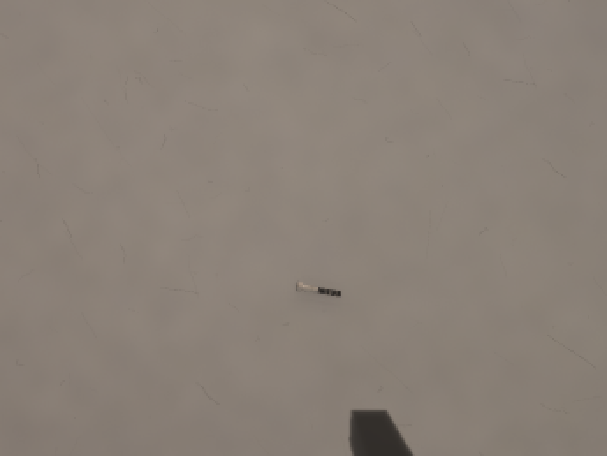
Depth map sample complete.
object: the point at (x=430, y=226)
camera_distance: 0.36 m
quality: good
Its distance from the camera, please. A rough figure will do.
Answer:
0.36 m
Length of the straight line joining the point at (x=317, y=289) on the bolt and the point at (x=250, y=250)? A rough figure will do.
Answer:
approx. 0.04 m
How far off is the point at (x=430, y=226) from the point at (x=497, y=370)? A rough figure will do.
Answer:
approx. 0.08 m
